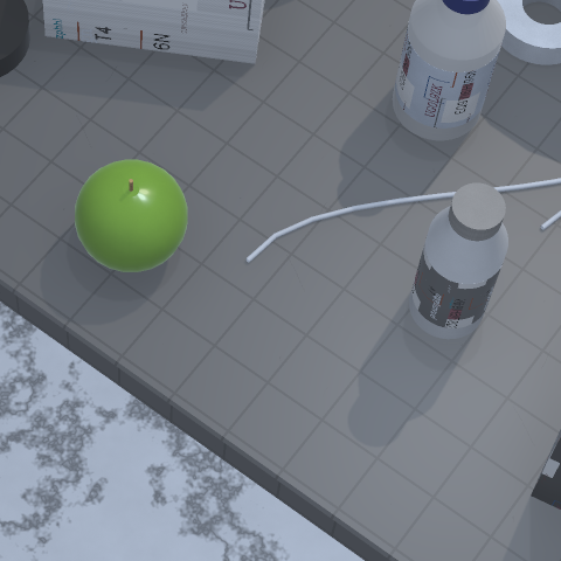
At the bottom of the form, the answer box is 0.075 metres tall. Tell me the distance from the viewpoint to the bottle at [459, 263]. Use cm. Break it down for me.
Actual span ≈ 4.4 cm
Edges: (423, 248), (498, 273)
Apparent span = √((498 - 423)² + (273 - 248)²) = 79 px
Focal length ≈ 1890 px
Depth = focal length · actual span / apparent span = 1890 · 4.4 / 79 = 105.3 cm
